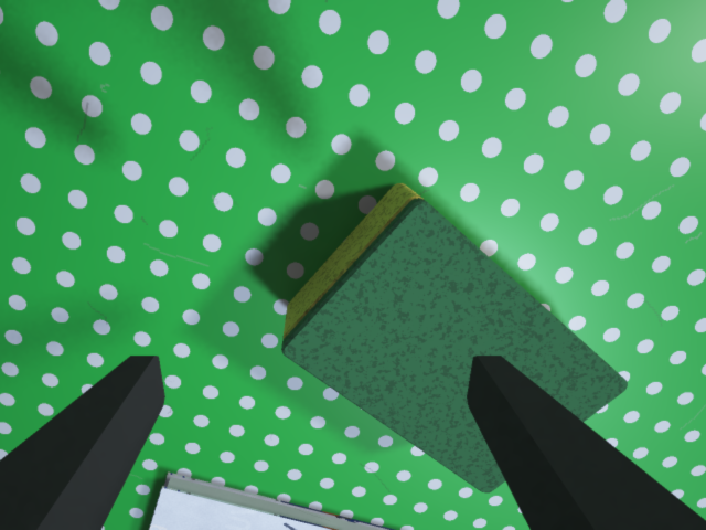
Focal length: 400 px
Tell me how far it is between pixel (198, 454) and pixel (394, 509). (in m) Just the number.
0.11
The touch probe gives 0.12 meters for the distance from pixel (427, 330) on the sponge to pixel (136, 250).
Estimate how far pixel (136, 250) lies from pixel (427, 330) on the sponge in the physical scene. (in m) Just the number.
0.12
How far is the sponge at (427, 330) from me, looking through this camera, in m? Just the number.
0.14
